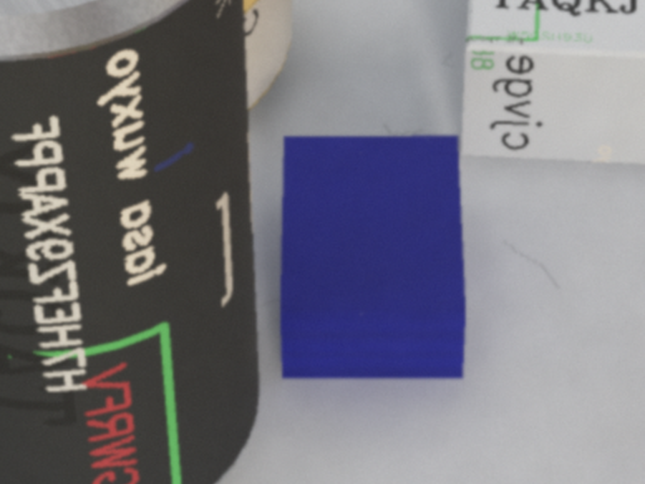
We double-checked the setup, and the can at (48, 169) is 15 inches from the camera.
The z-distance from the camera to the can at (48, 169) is 15 inches.
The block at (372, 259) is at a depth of 18.6 inches.
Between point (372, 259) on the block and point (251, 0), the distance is 2.5 inches.
